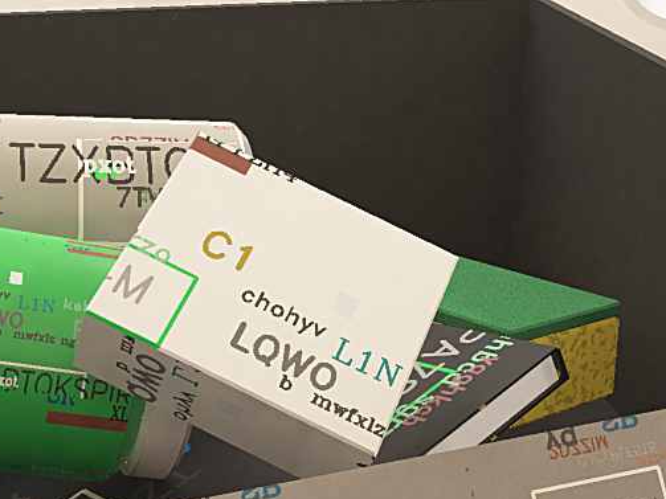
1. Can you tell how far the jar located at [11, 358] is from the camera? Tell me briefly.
Close to 35.7 cm.
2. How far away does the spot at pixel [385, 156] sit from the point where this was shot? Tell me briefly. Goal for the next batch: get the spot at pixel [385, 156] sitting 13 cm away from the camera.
About 68 cm.
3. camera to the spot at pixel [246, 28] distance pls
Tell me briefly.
Estimated at 63.4 cm.
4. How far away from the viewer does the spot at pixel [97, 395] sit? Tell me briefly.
Close to 36.4 cm.
